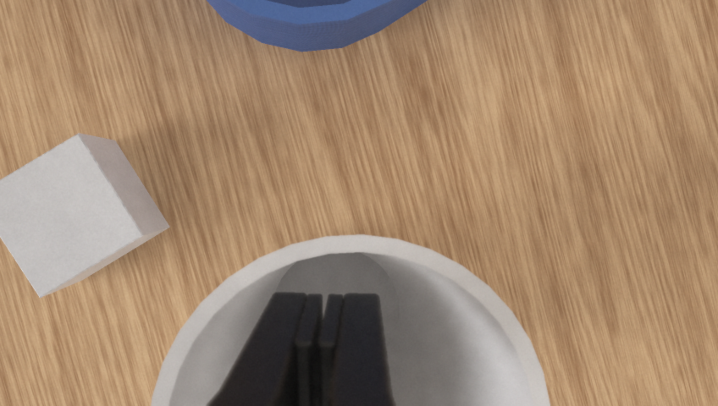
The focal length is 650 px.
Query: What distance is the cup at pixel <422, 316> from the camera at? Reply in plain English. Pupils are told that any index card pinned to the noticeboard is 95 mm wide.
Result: Its depth is about 191 mm.
